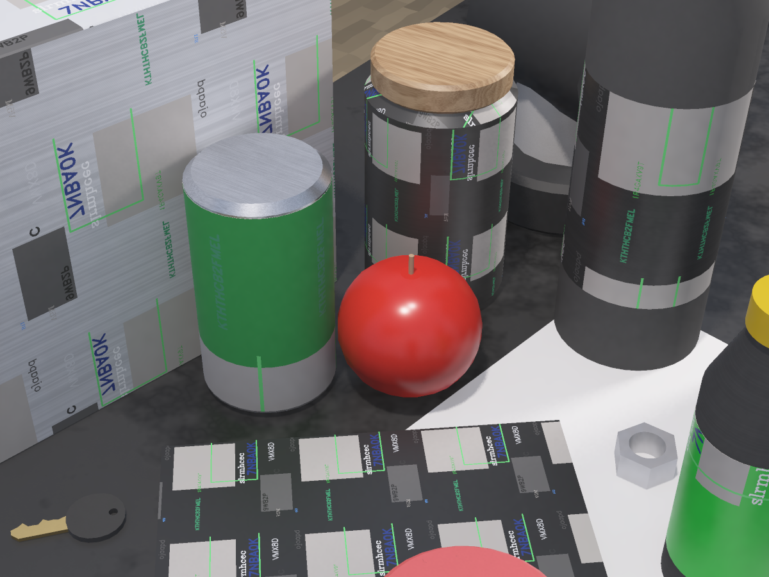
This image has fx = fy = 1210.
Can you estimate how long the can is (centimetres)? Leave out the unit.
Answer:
13.2
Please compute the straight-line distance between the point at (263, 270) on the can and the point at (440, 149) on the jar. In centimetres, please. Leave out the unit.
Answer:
10.9
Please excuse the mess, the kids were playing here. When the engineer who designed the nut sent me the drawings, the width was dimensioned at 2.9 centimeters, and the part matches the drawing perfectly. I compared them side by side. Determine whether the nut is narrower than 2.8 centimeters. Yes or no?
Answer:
no
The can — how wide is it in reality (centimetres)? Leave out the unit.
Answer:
6.7
